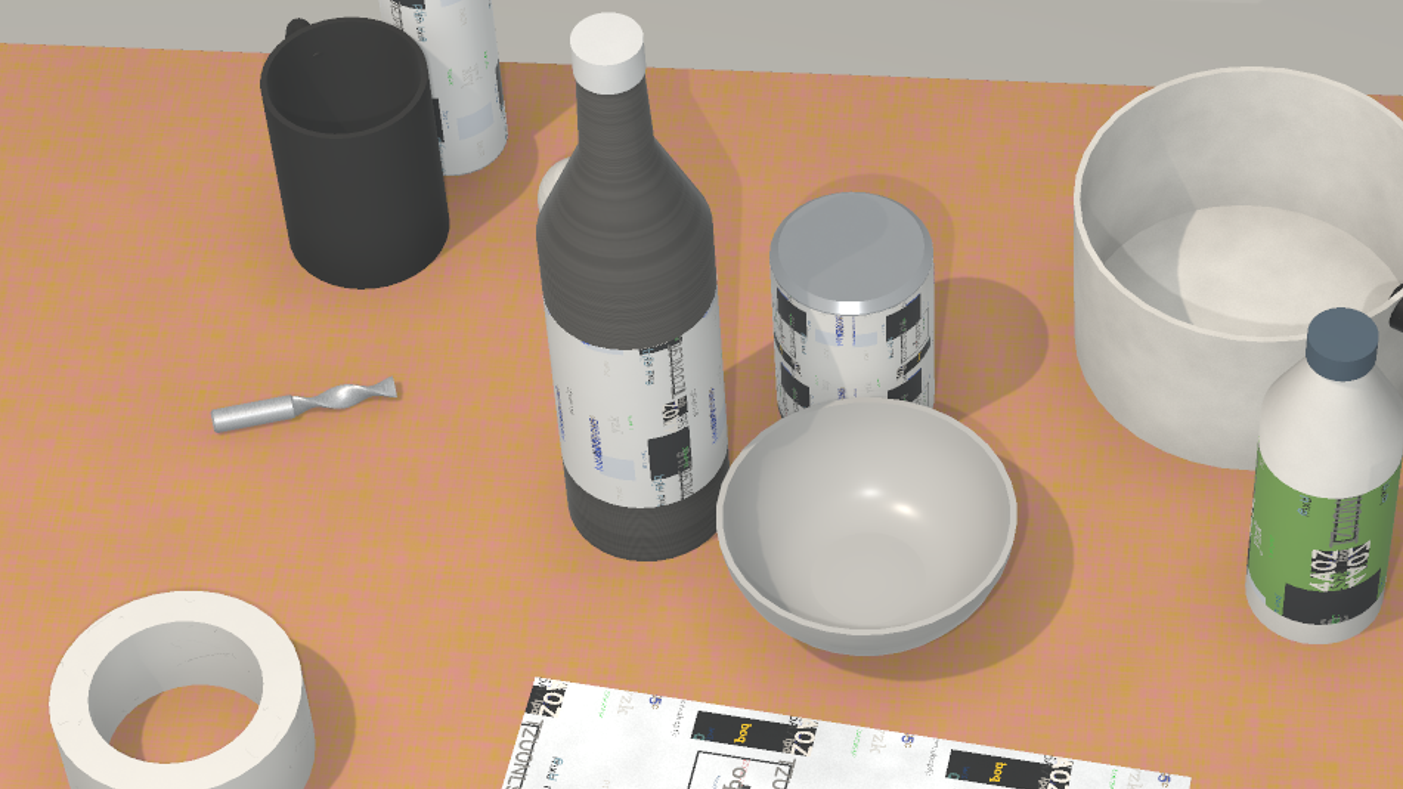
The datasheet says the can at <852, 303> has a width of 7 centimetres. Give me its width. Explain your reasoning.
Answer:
True size = 7.0 cm (given)
There's nothing to calculate: the width is 7.0 cm.
